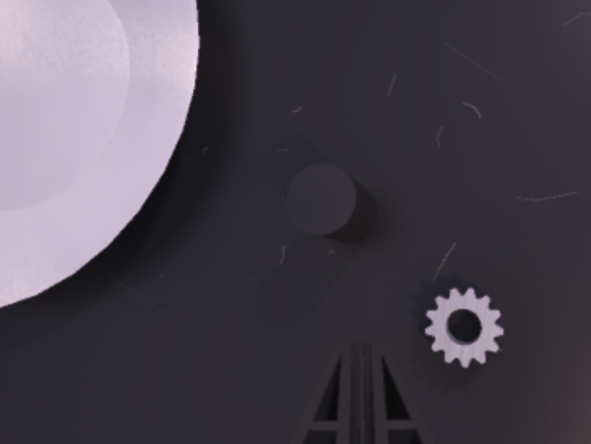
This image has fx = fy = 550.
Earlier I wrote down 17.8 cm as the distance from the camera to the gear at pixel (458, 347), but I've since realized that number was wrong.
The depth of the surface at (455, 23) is 22.5 cm.
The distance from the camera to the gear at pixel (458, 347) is 20 cm.
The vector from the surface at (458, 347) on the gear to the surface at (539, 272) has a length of 4.4 cm.
